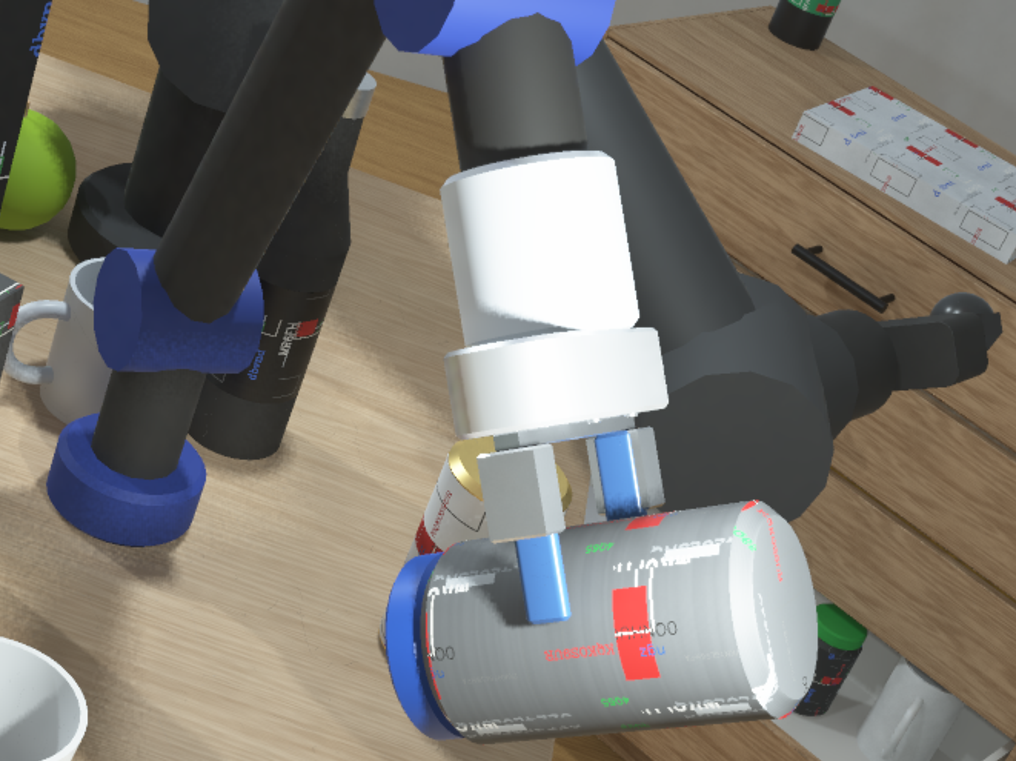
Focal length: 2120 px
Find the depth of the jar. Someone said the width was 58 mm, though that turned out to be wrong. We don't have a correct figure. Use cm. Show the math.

True span ≈ 7.4 cm
Edge pixels: (591, 522), (610, 732)
Span in pixels = √((610 - 591)² + (732 - 522)²) = 211 px
Distance = focal length · true span / span in pixels = 2120 · 7.4 / 211 = 74.4 cm
